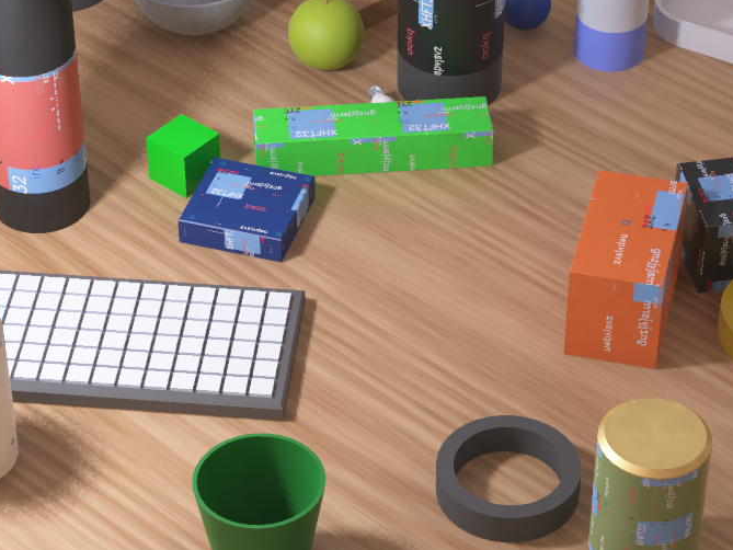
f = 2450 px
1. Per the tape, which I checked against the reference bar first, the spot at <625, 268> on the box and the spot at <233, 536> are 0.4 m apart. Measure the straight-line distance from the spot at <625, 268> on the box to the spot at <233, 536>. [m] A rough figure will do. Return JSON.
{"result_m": 0.4}
